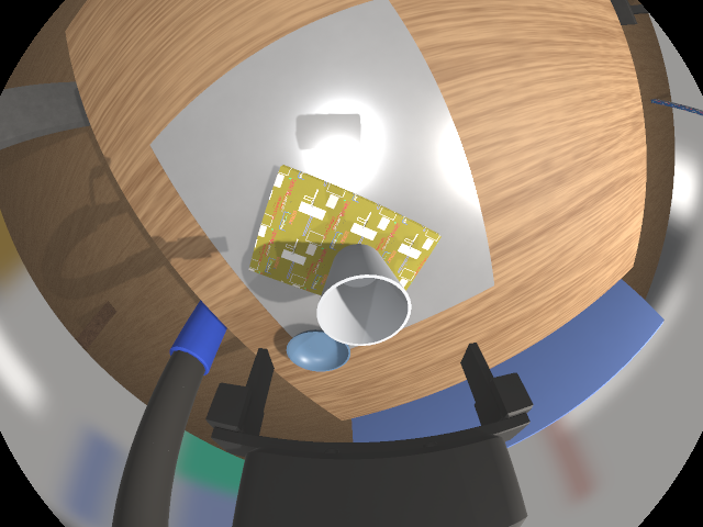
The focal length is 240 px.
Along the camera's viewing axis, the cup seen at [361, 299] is 11.2 inches out.
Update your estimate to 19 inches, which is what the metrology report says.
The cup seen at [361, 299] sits 19 inches from the camera.
